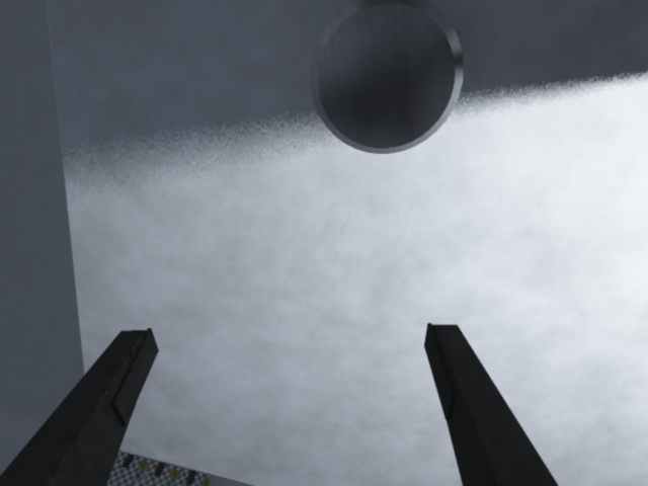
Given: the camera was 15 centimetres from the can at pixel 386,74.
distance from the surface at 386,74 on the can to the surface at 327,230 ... 17 centimetres
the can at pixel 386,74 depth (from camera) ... 15 centimetres
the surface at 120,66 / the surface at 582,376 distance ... 43.8 centimetres
